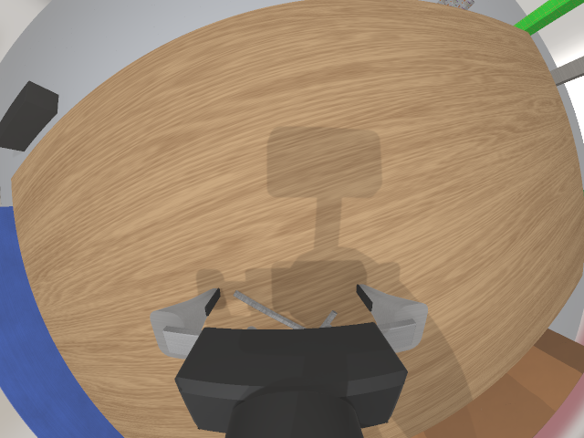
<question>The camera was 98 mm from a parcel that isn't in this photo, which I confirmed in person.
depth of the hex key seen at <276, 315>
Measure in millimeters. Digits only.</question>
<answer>164</answer>
